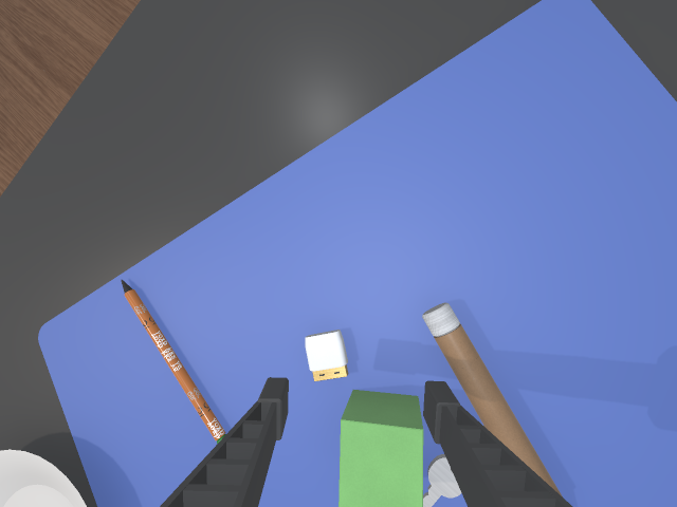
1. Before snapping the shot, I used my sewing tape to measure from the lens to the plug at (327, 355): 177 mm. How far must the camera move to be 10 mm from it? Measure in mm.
167 mm
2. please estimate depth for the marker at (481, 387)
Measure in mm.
154 mm
